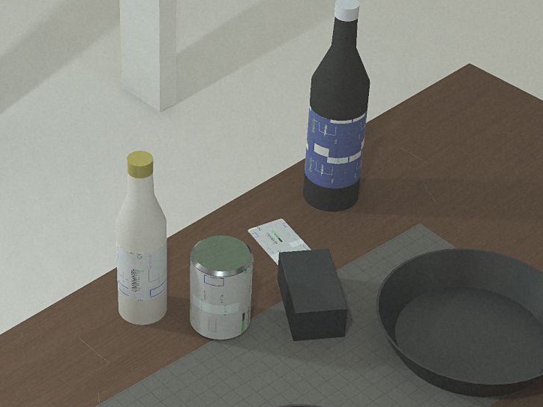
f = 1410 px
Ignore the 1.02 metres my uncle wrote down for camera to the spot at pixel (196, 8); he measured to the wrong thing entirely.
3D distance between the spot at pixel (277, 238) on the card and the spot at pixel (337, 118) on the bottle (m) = 0.18
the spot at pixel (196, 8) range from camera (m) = 3.57
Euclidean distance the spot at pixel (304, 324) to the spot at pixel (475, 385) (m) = 0.22
